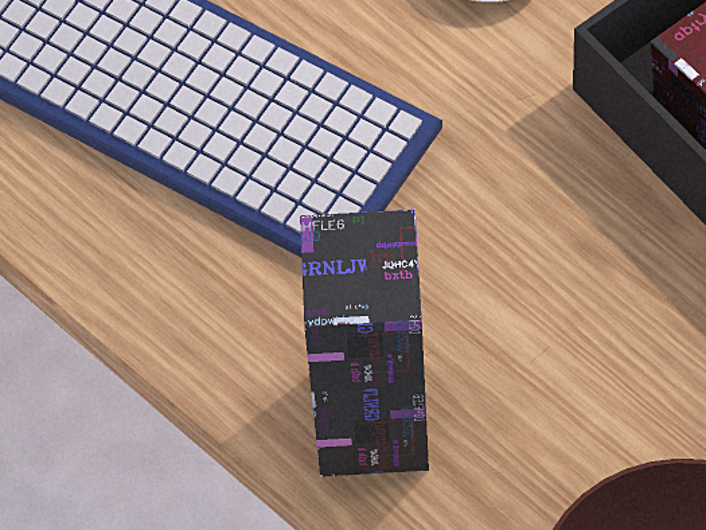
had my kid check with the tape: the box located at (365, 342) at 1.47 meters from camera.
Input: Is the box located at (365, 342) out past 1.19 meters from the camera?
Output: Yes.
